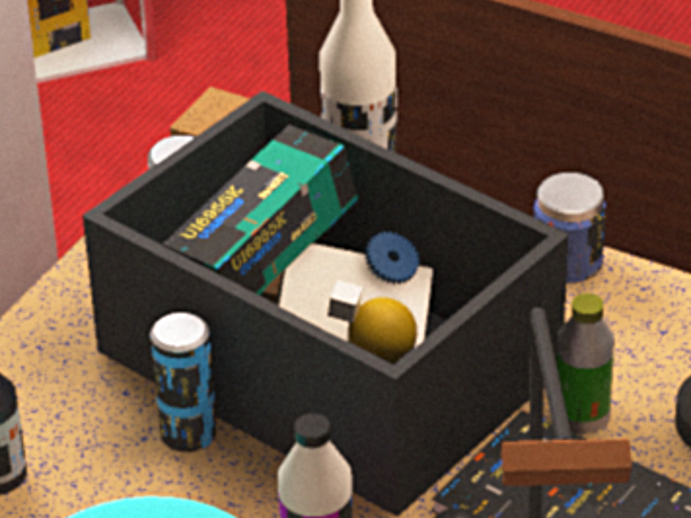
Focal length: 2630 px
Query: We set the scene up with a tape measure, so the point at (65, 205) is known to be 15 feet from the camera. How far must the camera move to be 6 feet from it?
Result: That would be 9 feet.
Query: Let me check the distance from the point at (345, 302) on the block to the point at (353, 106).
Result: I get 1 foot.
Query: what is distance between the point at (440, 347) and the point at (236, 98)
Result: It comes to 2 feet.
